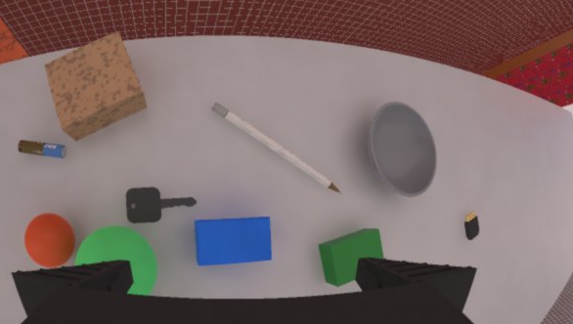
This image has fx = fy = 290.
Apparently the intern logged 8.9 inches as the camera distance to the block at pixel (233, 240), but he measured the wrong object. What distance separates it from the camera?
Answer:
about 7.5 inches
